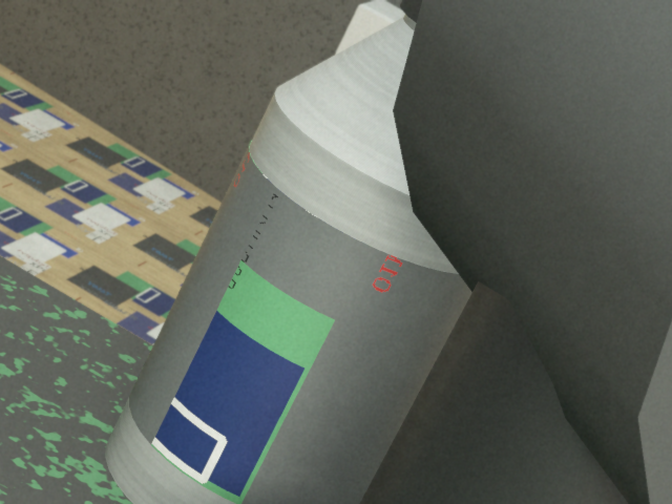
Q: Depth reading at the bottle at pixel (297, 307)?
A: 44 cm
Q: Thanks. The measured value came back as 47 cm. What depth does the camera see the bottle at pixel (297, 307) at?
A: 47 cm
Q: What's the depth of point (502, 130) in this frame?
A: 35 cm
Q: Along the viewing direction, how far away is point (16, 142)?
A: 299 cm
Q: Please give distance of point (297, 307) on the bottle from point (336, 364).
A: 2 cm
